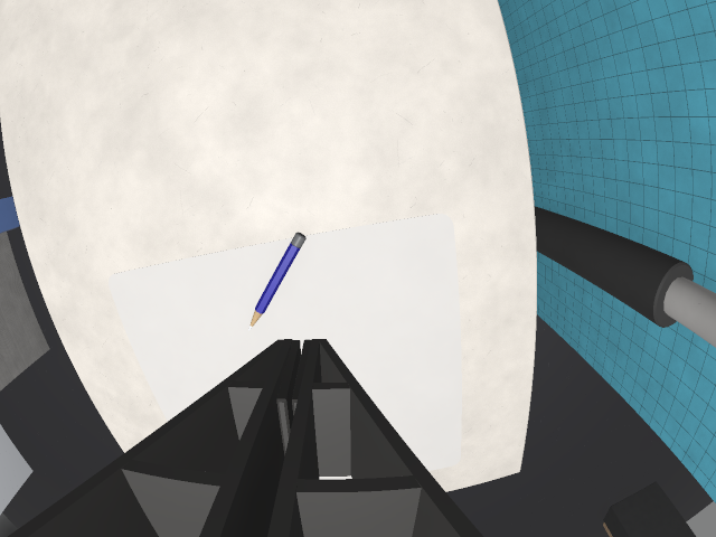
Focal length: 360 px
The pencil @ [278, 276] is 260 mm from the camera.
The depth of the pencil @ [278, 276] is 260 mm.
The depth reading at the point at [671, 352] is 311 mm.
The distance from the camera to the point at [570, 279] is 558 mm.
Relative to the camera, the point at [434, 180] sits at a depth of 251 mm.
